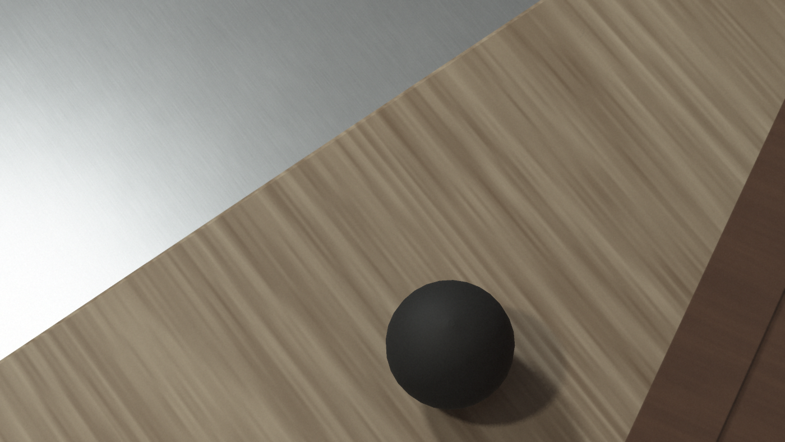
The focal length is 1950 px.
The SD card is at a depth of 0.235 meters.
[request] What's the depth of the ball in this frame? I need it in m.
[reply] The ball sits about 0.624 meters away.
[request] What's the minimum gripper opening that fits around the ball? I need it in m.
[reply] 0.042 meters wide.
